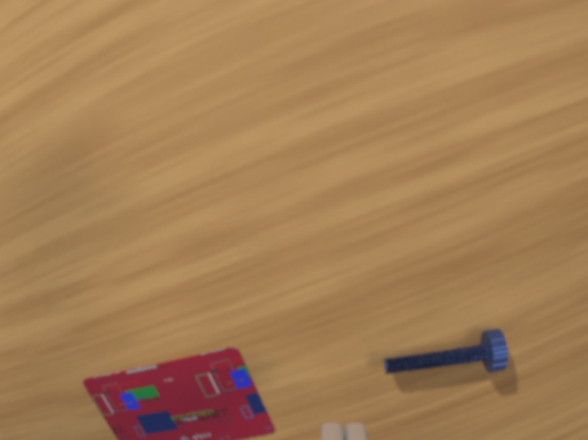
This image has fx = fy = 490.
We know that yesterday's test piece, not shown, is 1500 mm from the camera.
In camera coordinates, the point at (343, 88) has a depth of 176 mm.
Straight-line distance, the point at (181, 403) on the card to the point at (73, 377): 57 mm.
